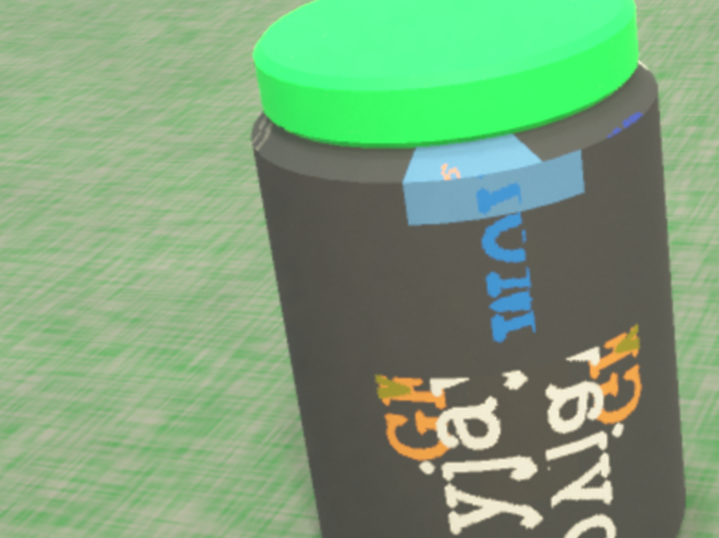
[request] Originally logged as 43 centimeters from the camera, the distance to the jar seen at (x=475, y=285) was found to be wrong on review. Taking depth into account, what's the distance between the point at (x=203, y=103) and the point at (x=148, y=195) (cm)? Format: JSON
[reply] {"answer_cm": 10.9}
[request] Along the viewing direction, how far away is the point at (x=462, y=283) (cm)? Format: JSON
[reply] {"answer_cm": 33.9}
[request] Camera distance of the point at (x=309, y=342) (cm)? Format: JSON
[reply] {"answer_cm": 36.6}
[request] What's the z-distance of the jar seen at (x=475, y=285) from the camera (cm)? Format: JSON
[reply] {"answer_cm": 33.9}
